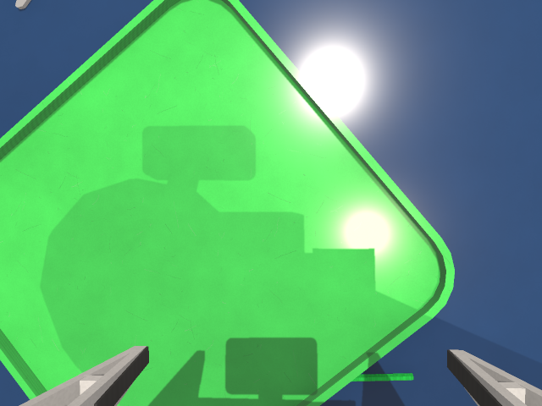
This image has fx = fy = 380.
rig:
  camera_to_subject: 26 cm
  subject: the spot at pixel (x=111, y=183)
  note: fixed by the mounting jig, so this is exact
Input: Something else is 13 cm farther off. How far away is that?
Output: 39 cm
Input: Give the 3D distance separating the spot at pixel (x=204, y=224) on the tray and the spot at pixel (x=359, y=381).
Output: 14.4 cm
